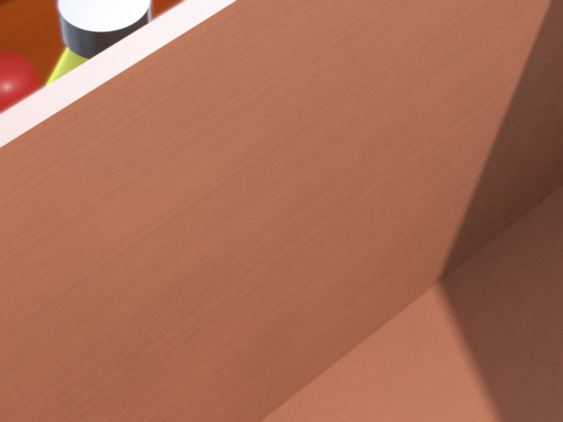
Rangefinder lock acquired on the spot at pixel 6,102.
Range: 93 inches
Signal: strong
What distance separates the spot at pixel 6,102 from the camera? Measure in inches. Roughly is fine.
93 inches
